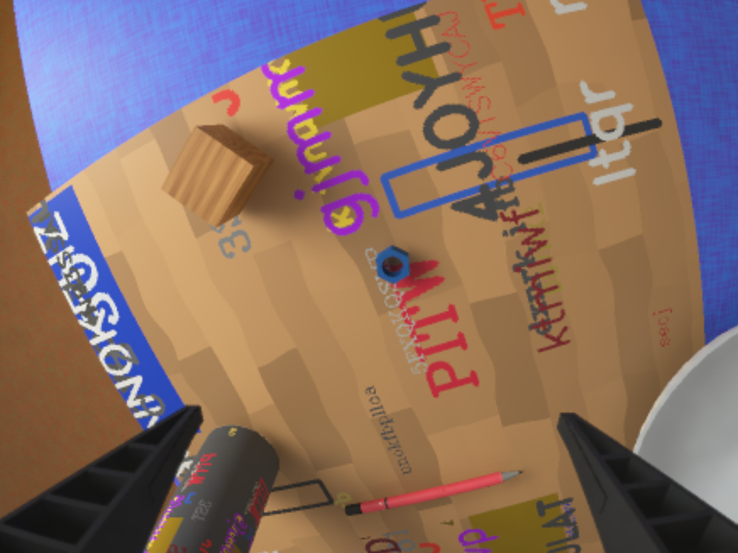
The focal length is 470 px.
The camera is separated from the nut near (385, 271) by 24 centimeters.
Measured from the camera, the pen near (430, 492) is 28.3 centimeters away.
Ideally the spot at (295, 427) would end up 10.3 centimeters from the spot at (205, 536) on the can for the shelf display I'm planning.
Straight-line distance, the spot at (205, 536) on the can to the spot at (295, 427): 9.8 centimeters.
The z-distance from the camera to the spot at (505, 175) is 22.3 centimeters.
